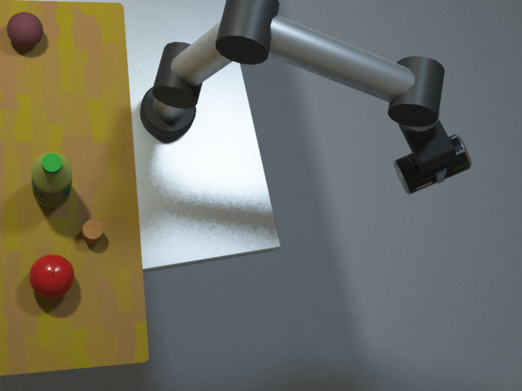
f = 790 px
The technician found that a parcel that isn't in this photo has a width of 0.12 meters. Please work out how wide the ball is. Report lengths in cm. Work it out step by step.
Depth ≈ 136.1 cm
Opposite edges: (7, 29), (42, 29)
Size in the image = 42 - 7 = 35 px
Actual size = depth * size in the image / focal length = 136.1 * 35 / 790 = 6.0 cm
